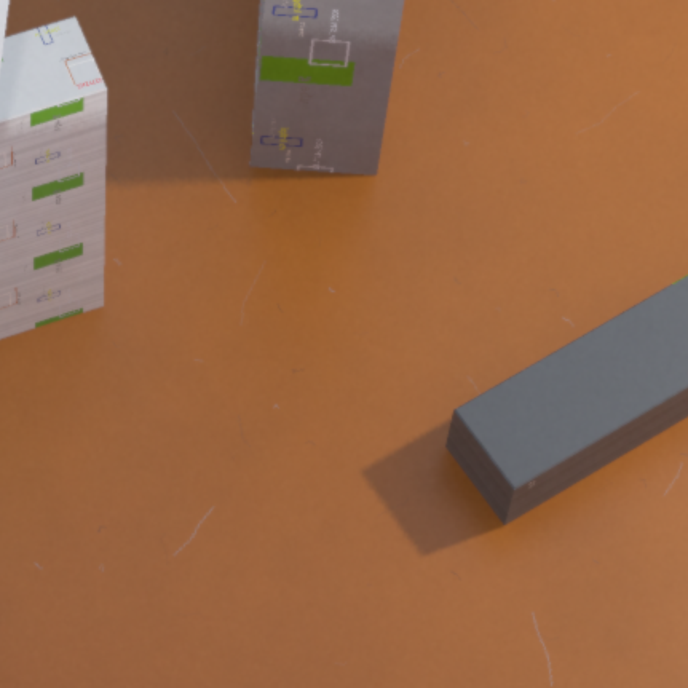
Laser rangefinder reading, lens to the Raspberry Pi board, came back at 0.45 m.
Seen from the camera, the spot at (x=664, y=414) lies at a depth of 1.5 m.
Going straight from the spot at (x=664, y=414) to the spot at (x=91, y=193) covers 0.3 m.
